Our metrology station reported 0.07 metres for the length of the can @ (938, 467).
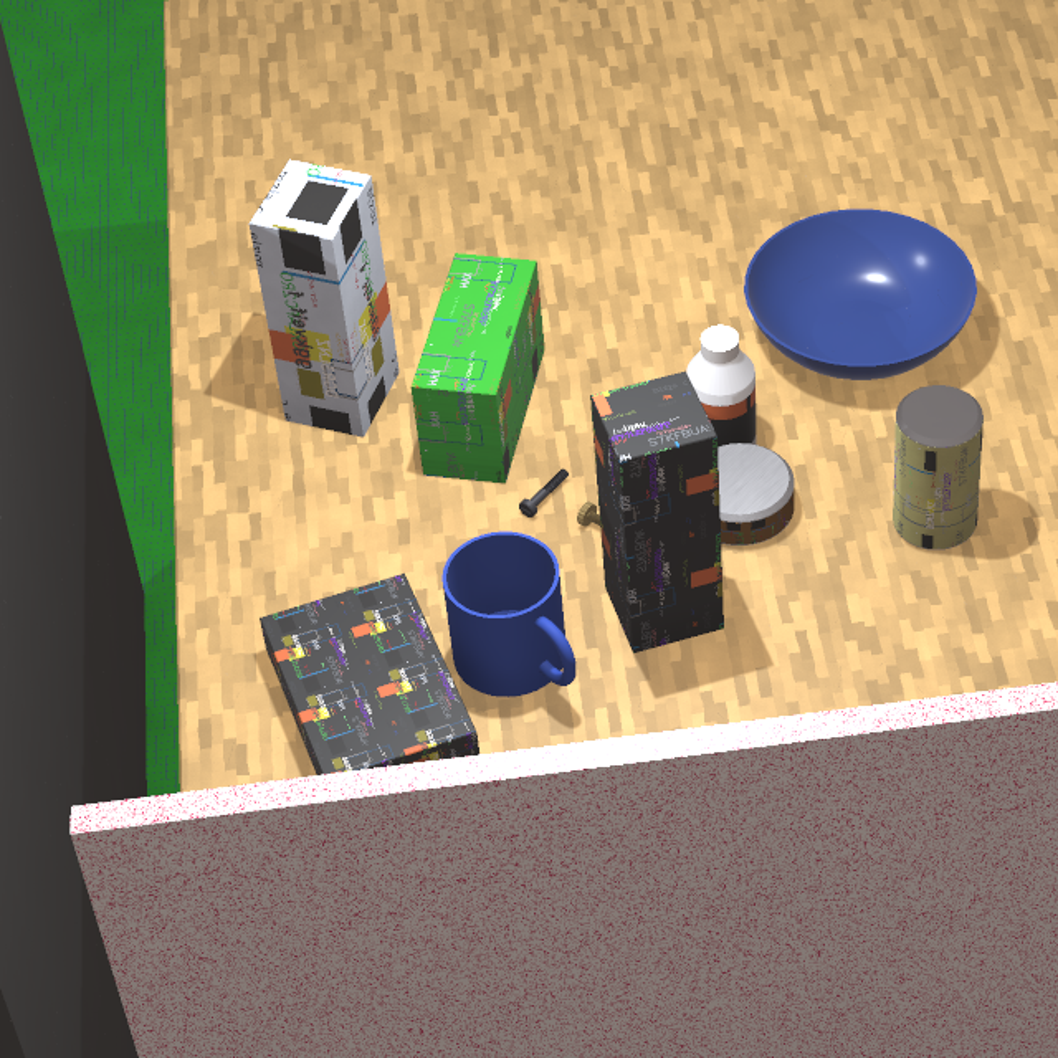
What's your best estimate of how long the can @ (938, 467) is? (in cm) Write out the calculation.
Physical size ≈ 7.0 cm, as given
No estimate is needed, so the answer is 7.0 cm.
